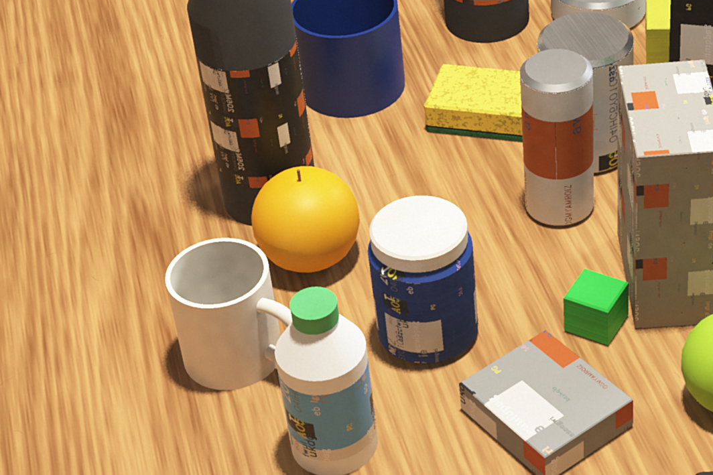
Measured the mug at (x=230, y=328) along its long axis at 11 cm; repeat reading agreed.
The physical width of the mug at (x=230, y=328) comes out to 8 cm.
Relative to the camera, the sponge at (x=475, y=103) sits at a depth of 144 cm.
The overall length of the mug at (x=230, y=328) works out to 11 cm.
